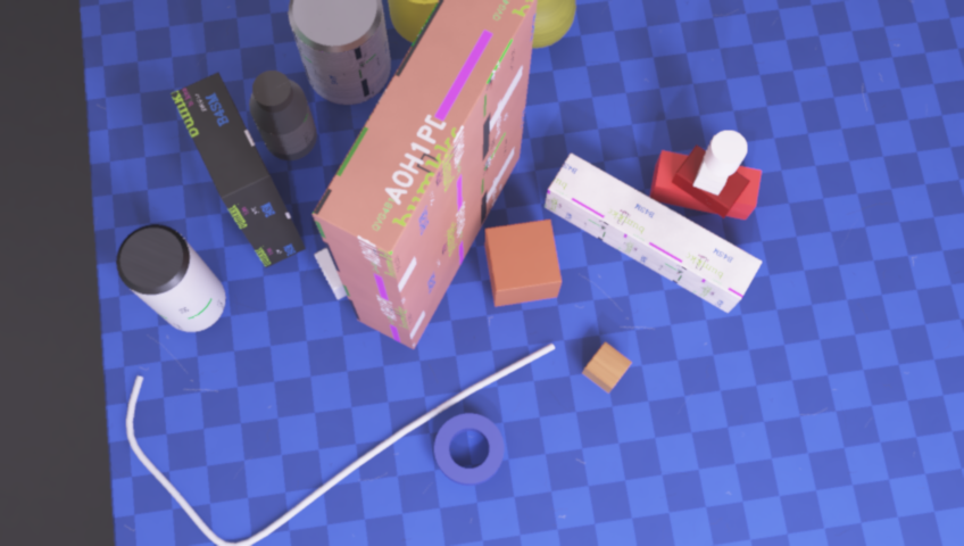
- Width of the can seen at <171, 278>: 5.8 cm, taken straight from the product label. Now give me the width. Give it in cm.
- 5.8 cm
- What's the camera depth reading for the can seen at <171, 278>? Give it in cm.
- 96.4 cm
